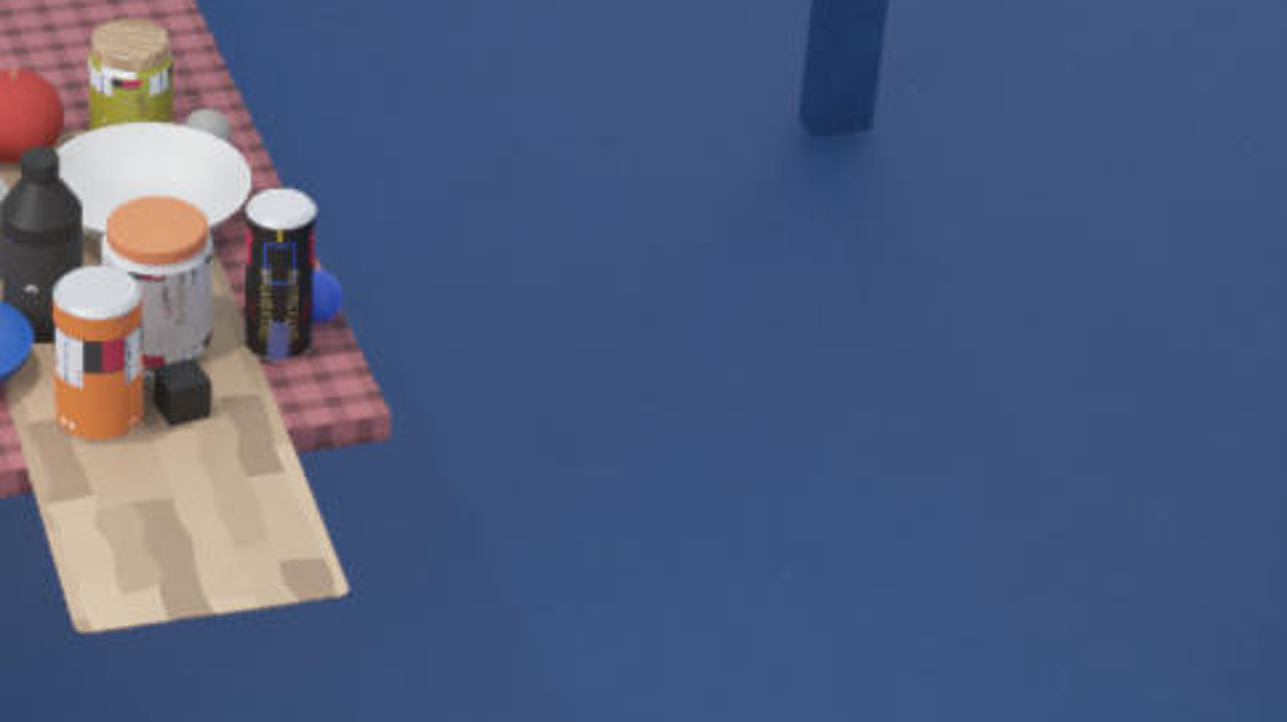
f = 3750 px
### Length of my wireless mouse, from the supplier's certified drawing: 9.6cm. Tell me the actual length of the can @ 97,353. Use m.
0.13 metres

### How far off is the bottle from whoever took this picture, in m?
2.89 metres

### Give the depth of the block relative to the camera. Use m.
2.86 metres

